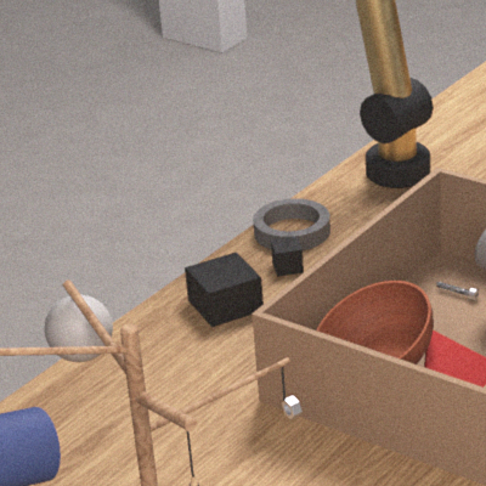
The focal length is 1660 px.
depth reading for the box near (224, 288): 2 meters
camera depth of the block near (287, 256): 2.1 meters
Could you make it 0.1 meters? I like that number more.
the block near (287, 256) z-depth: 2.1 meters
